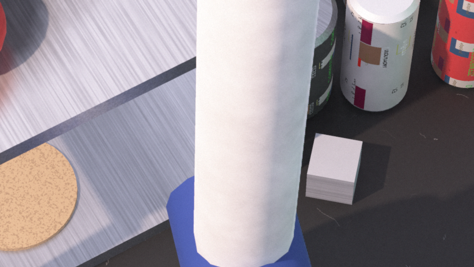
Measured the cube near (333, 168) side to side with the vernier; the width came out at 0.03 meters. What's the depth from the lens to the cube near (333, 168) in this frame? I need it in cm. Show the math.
True size = 3.0 cm (as stated)
Opposite edges: (309, 164), (358, 173)
Size in pixels = sqrt((358 - 309)^2 + (173 - 164)^2) = 50 px
Focal length ≈ 2020 px
Distance from the camera = focal length * true size / size in pixels = 2020 * 3.0 / 50 = 121.2 cm
